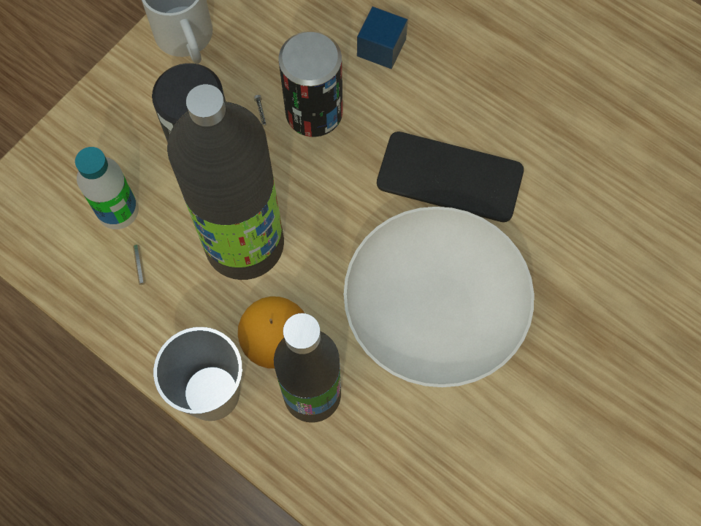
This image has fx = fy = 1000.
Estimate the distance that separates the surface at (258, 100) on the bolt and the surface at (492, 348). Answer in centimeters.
39.1 cm.
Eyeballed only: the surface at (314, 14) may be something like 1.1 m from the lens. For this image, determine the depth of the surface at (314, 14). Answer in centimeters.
119.6 cm.
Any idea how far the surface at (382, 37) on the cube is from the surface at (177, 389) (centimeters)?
45.7 cm.
